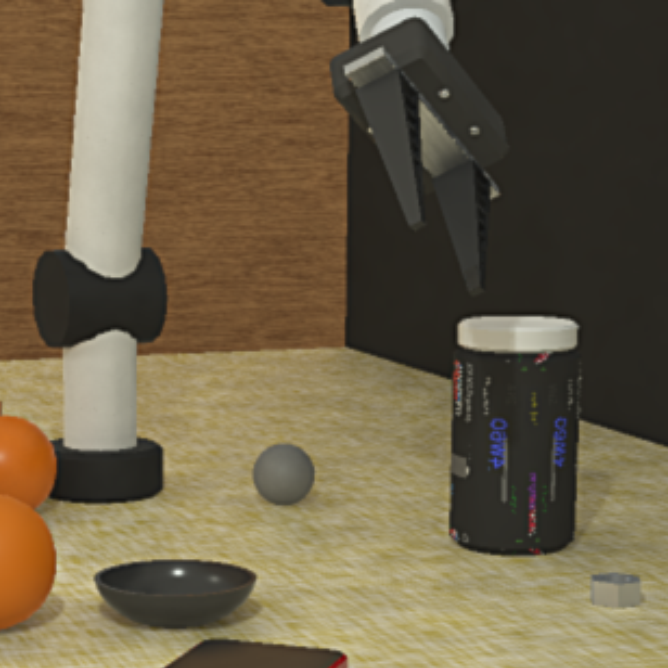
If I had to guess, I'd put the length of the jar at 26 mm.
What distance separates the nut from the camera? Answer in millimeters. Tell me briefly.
The camera is separated from the nut by 1121 millimetres.
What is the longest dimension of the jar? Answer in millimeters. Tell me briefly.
The span of the jar along its longest direction is 142 millimetres.
